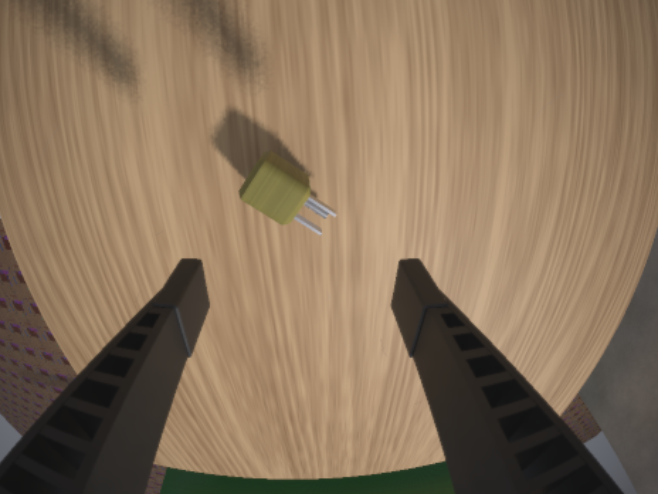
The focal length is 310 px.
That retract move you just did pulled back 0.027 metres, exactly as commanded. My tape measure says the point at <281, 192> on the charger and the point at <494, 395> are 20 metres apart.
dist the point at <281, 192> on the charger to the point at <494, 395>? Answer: I think there's been a mix-up: it looks like 0.121 metres, not 20 metres.
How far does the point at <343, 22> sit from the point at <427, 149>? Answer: 0.087 metres.
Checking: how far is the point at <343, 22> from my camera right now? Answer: 0.135 metres.
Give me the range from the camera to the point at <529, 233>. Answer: 0.204 metres.
